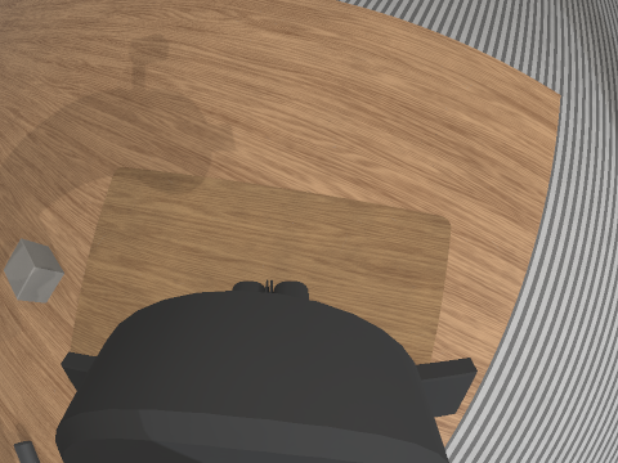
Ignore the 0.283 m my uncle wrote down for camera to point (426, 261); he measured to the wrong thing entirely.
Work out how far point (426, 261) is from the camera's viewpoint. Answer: 0.248 m
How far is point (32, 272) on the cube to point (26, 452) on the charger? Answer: 0.223 m
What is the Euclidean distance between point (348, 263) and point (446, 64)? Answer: 0.231 m
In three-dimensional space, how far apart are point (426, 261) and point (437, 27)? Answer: 1.304 m
